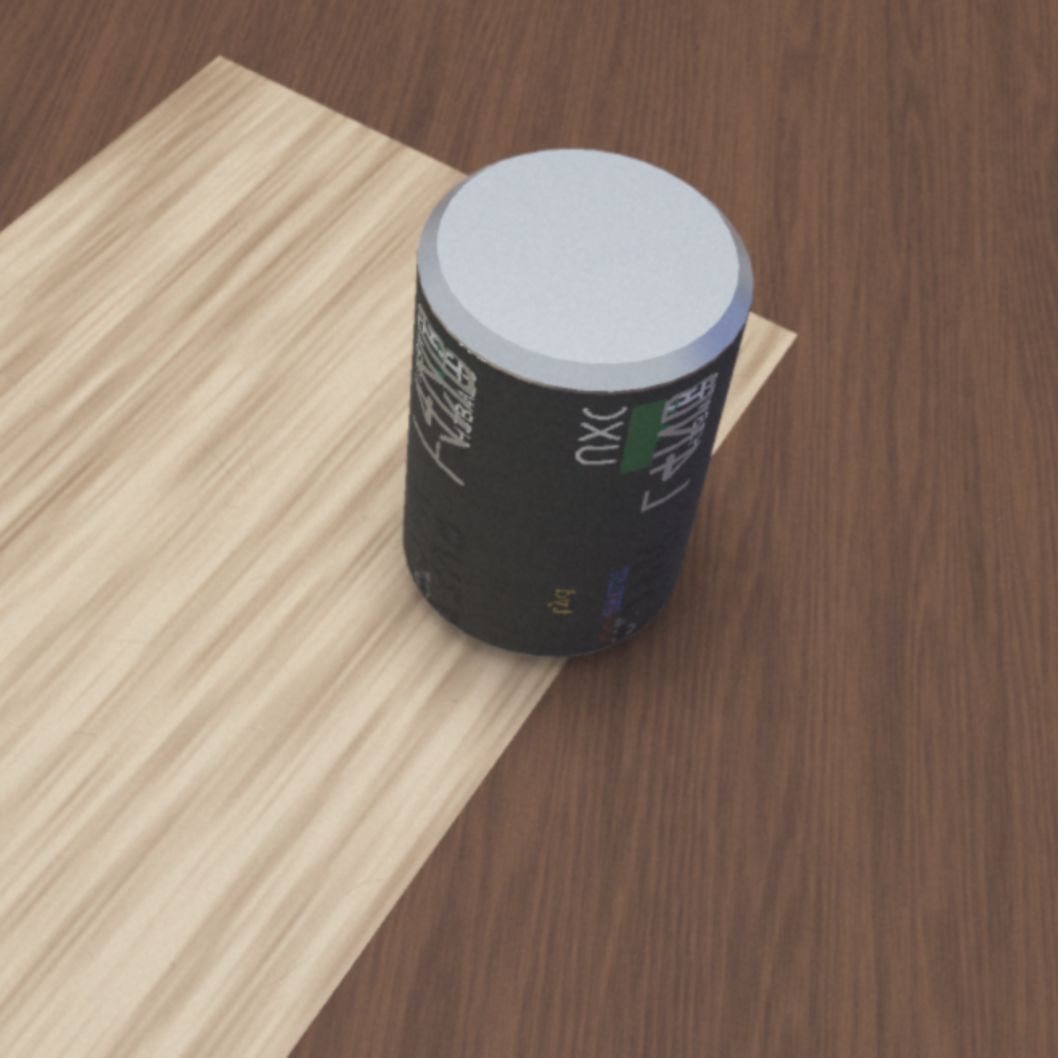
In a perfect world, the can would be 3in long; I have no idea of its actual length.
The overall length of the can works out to 4.9in.
